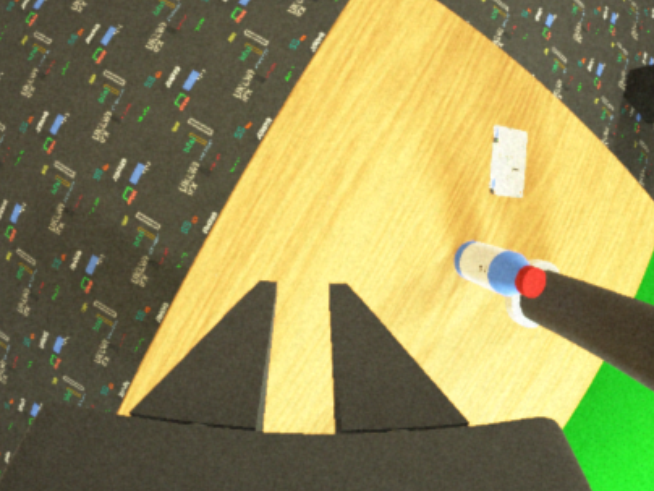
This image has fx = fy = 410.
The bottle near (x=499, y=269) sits 15.5 inches from the camera.
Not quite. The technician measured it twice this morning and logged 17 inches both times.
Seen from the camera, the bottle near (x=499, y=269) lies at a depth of 17 inches.
